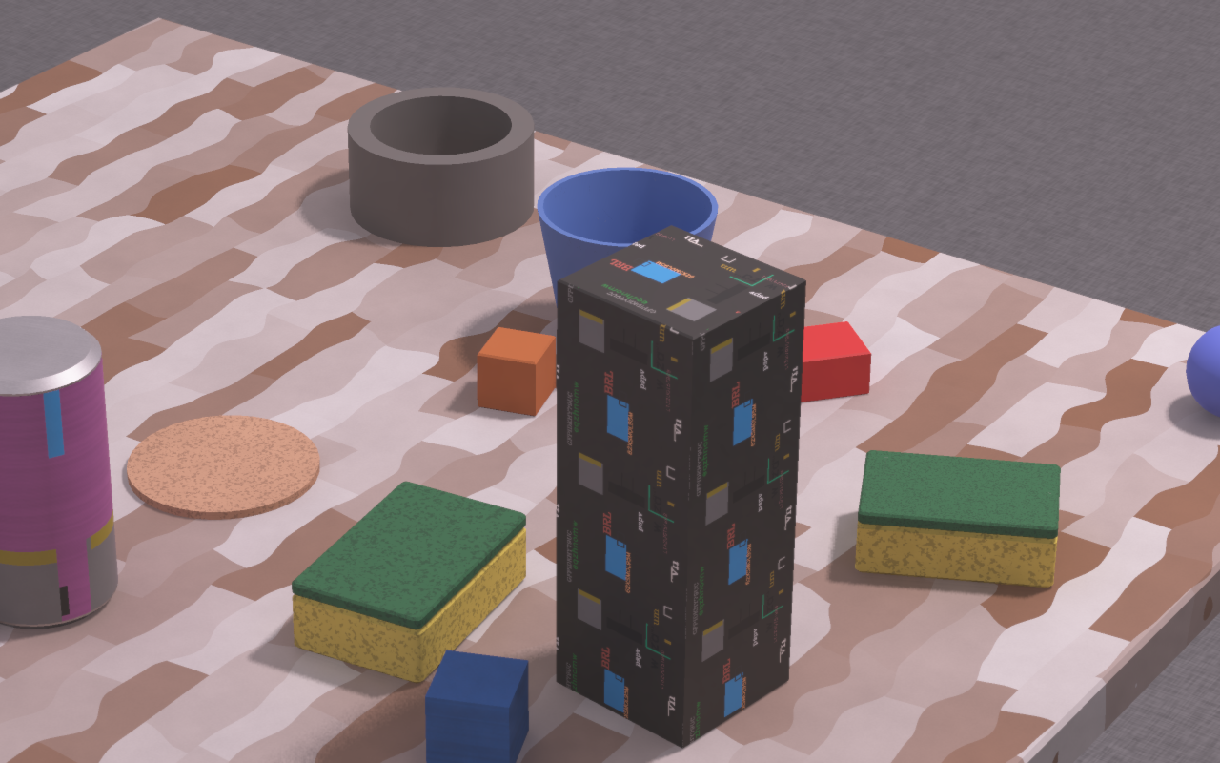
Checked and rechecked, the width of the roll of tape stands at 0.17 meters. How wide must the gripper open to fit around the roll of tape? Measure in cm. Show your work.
Physical span: about 17.0 cm, as given
So the width is 17.0 cm.
